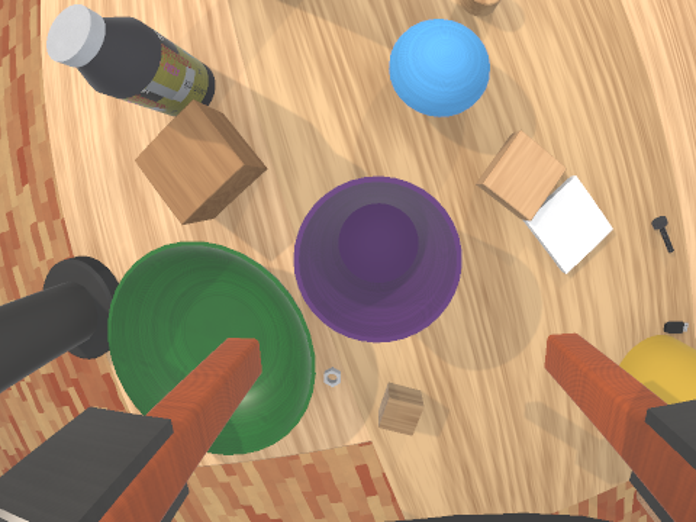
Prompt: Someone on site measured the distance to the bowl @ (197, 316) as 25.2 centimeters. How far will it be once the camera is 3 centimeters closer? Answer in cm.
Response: 22.2 centimeters

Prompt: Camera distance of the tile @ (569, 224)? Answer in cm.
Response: 22.2 centimeters

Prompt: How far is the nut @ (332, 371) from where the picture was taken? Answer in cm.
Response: 24.9 centimeters

